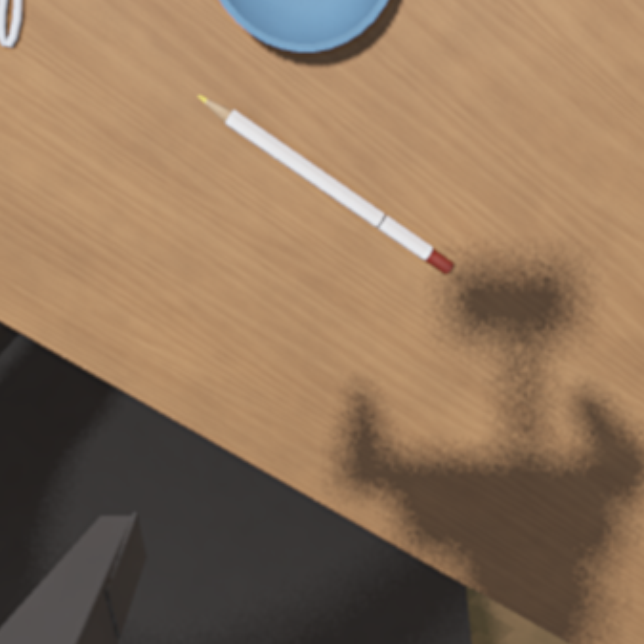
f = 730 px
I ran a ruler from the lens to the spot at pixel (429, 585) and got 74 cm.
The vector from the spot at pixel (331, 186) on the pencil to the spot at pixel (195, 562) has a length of 42 cm.
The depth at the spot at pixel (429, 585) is 74 cm.
